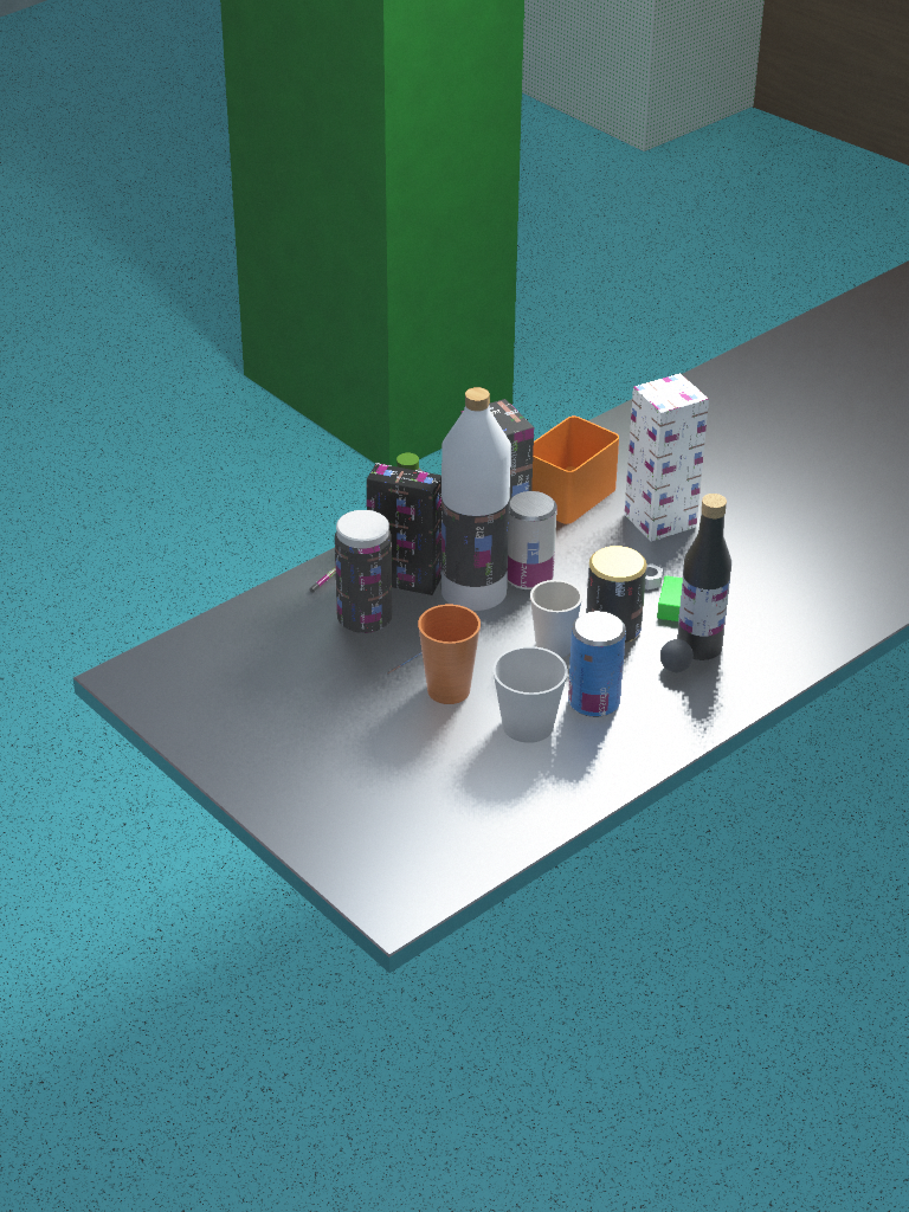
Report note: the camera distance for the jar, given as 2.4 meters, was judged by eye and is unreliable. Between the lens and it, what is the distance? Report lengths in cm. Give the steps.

True size: about 7.0 cm
Endpoints: (336, 572), (391, 571)
Size in pixels = sqrt((391 - 336)^2 + (572 - 571)^2) = 55 px
Focal length: about 2130 px
Depth = focal length * true size / size in pixels = 2130 * 7.0 / 55 = 271.1 cm
